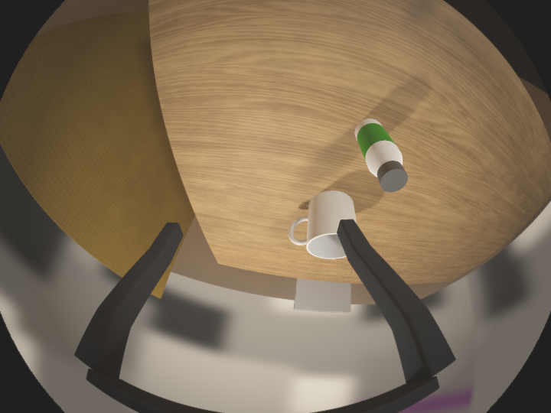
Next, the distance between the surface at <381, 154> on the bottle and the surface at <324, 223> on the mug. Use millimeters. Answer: 141
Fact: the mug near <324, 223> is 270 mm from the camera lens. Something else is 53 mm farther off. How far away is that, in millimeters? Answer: 323
